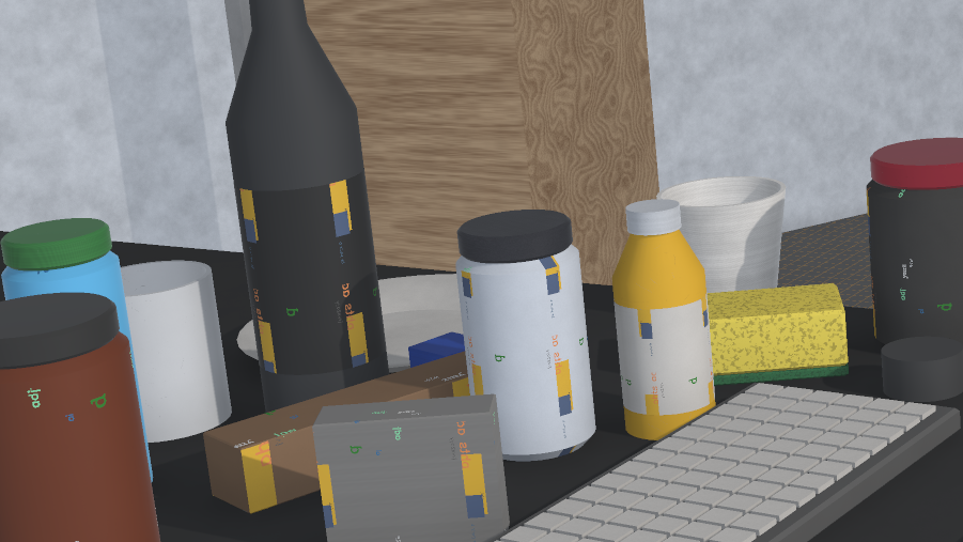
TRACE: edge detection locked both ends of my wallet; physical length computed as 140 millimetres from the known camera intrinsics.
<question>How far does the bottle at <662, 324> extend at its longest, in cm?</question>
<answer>~12.9 centimeters</answer>
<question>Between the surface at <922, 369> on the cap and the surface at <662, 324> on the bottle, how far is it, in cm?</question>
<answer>~15.5 centimeters</answer>
